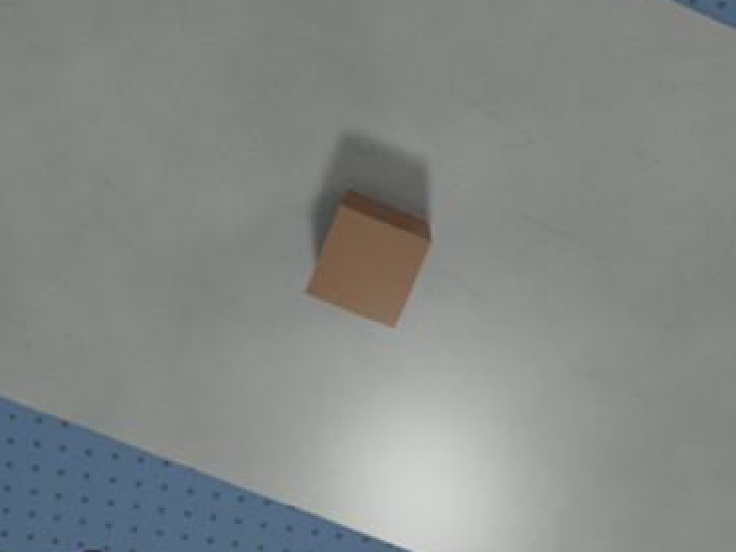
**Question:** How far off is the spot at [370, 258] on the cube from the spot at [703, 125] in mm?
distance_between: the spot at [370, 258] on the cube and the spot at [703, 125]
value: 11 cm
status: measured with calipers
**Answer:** The stated value is 110 millimetres.

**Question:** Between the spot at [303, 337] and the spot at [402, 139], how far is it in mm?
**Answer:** 72 millimetres

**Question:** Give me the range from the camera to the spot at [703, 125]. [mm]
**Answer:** Depth: 249 millimetres.

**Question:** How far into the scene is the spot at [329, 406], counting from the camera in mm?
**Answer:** 280 millimetres.

